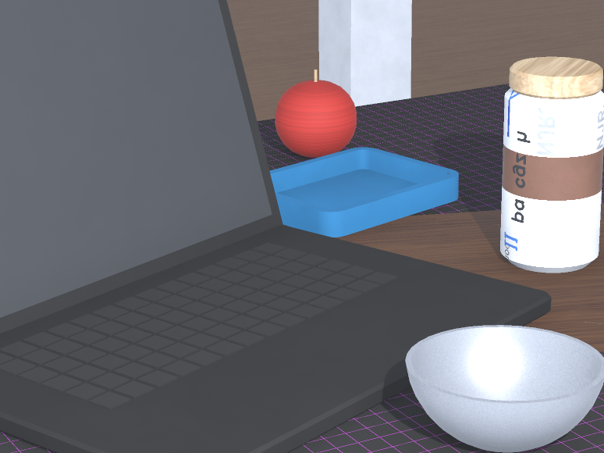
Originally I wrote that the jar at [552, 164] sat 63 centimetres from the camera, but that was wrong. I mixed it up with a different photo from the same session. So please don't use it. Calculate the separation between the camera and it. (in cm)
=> 116.1
